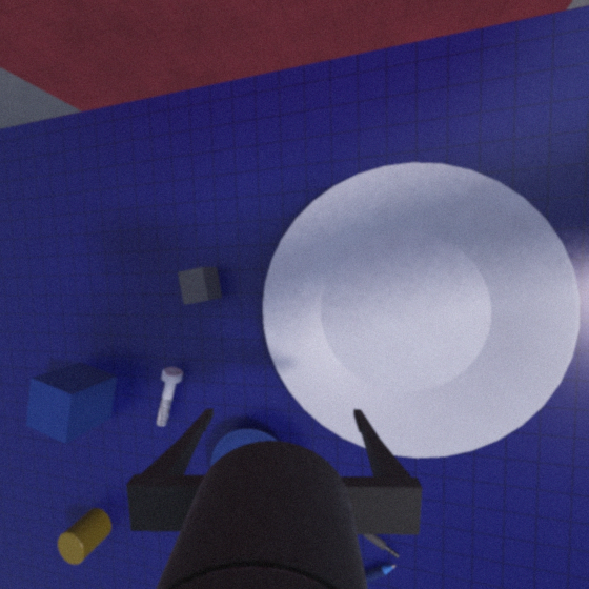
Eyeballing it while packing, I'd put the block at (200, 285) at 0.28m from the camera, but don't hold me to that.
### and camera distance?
About 0.265m

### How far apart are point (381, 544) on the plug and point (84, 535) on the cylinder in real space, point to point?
About 0.308m

